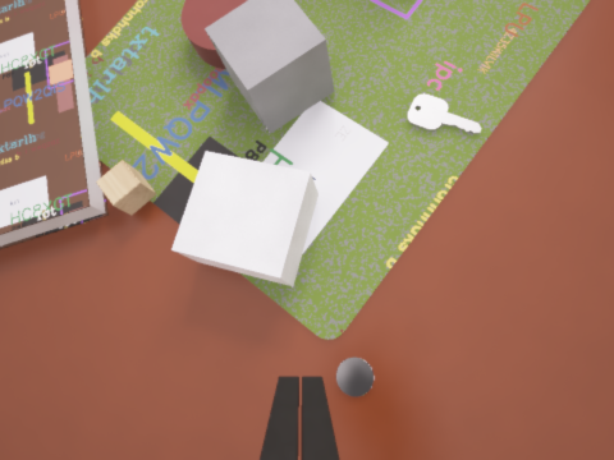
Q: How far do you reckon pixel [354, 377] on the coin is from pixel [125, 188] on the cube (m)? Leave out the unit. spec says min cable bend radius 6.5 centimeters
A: 0.172
